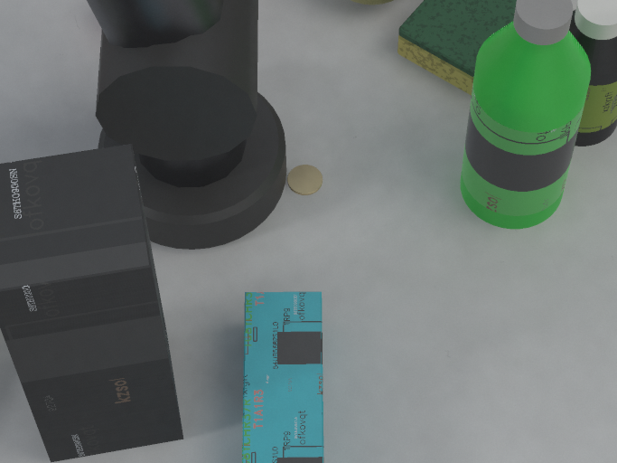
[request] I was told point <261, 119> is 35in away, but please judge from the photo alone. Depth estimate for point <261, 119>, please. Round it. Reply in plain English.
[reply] In camera coordinates, point <261, 119> has a depth of 37in.
